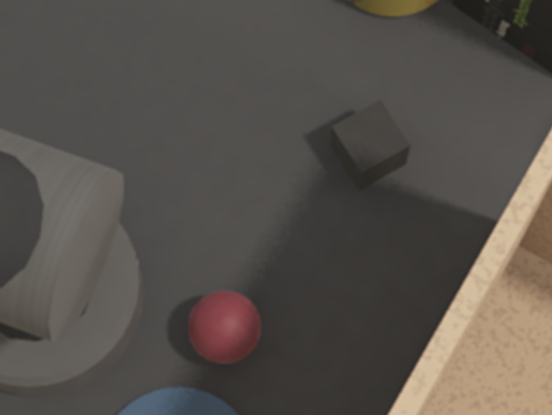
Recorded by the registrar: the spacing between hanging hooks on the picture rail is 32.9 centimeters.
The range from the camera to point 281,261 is 85.3 centimeters.
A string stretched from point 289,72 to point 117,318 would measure 18.7 centimeters.
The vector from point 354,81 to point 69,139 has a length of 17.1 centimeters.
